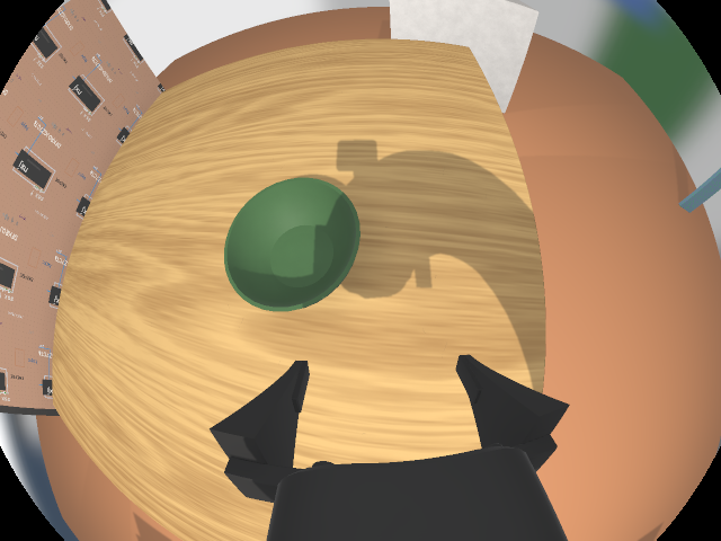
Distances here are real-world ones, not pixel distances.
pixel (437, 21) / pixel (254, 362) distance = 60 inches
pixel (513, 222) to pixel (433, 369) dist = 6 inches
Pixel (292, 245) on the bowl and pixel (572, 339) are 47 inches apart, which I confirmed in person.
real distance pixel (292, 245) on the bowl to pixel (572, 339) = 47 inches
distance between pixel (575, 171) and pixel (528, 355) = 63.9 inches
